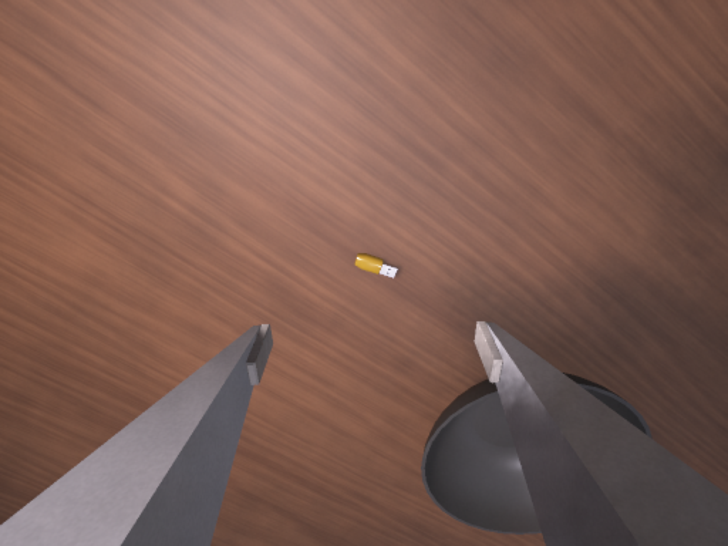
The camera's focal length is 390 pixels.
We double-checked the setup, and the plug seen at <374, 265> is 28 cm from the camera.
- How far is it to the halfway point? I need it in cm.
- 14 cm
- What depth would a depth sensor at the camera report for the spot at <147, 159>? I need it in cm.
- 26.2 cm
